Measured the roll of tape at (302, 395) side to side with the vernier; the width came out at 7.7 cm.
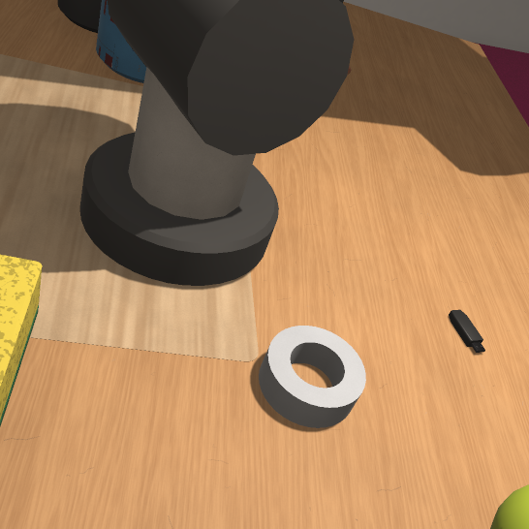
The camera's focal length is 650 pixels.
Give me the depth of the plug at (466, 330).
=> 61.6 cm.
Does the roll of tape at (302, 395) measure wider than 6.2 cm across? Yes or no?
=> Yes.
